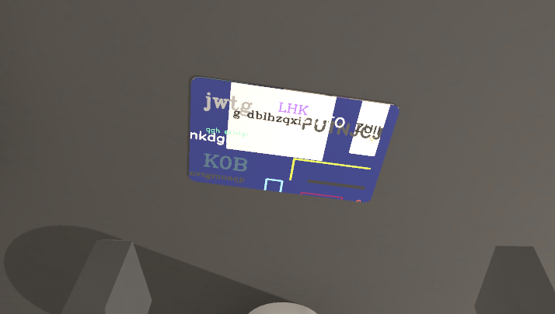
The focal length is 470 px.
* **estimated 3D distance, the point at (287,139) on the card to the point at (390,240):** 8 centimetres
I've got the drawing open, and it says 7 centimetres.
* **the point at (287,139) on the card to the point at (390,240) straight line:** 7 centimetres
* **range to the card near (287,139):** 18 centimetres
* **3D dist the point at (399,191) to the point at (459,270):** 6 centimetres
